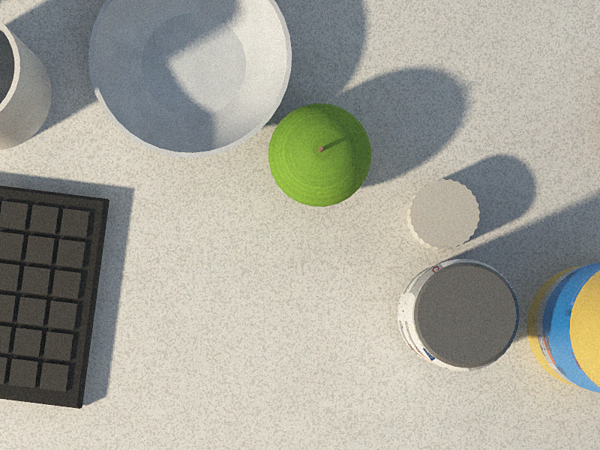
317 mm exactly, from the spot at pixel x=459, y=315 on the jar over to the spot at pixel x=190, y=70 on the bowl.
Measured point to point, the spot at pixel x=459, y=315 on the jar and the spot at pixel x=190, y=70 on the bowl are 317 mm apart.
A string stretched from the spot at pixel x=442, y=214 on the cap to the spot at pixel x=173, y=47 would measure 259 mm.
